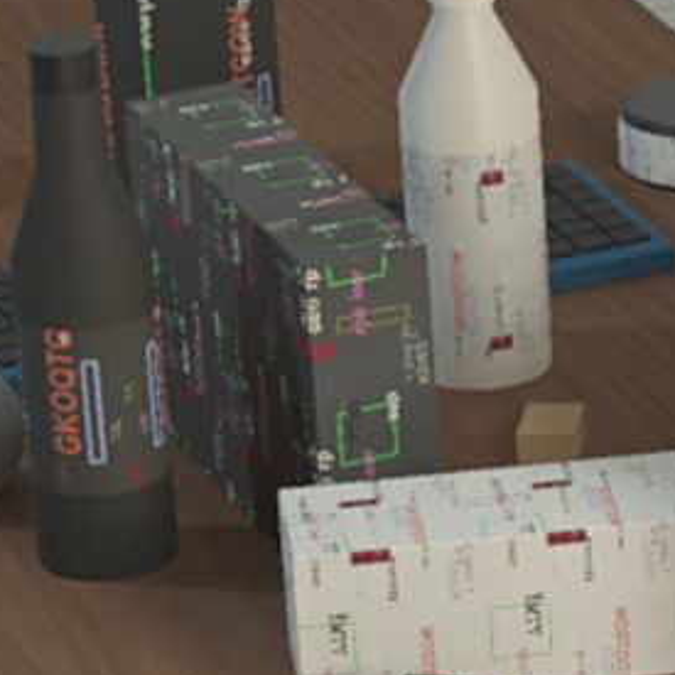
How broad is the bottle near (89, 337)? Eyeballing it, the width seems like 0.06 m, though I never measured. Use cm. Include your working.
Depth ≈ 233.1 cm
Edge pixels: (16, 312), (155, 299)
Apparent span = √((155 − 16)² + (312 − 299)²) = 140 px
Focal length ≈ 5600 px
True span = depth × apparent span / focal length = 233.1 × 140 / 5600 = 5.8 cm
